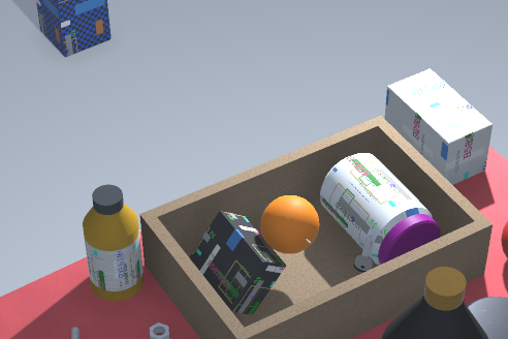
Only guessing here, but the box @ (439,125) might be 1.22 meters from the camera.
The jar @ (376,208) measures 0.08 meters across.
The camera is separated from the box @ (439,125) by 1.5 meters.
